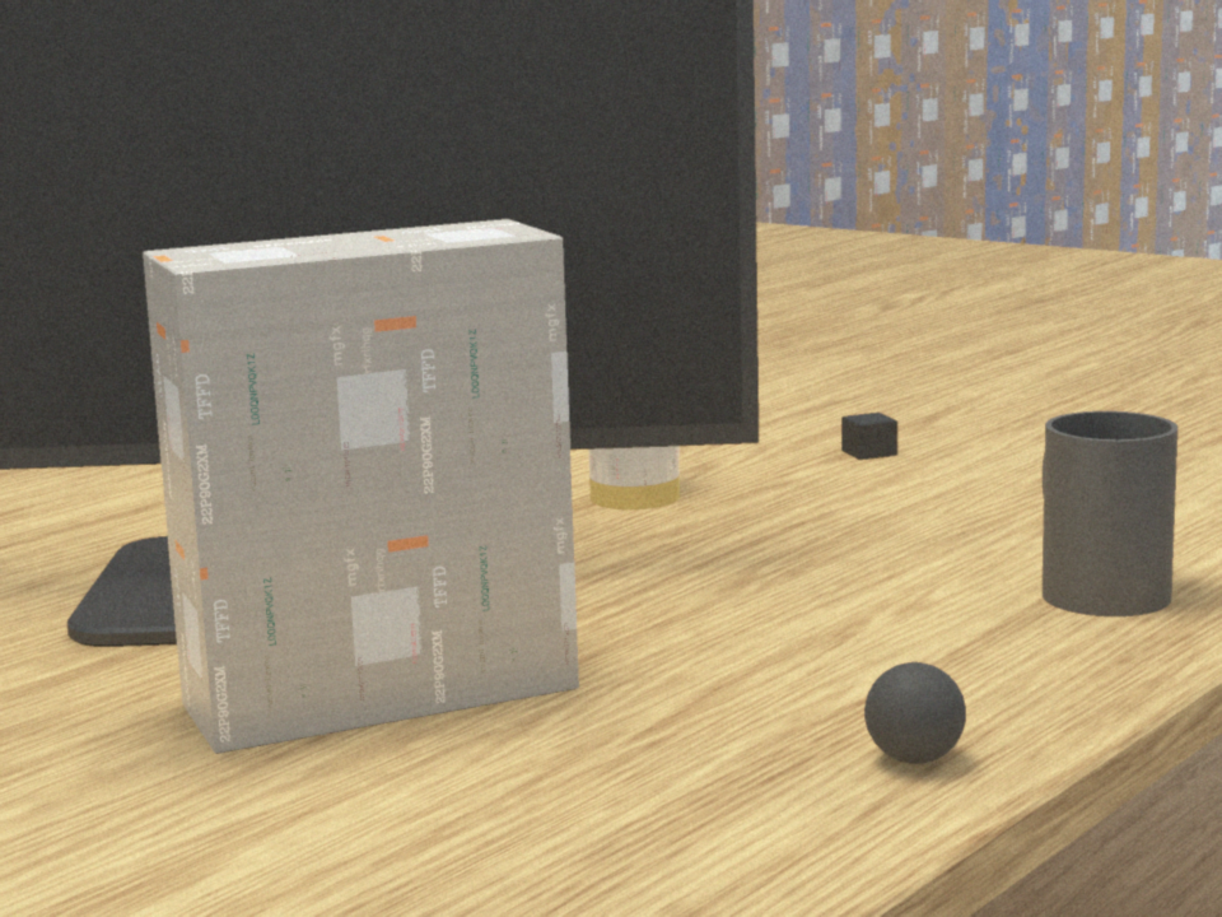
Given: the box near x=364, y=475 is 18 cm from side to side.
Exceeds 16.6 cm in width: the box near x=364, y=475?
Yes
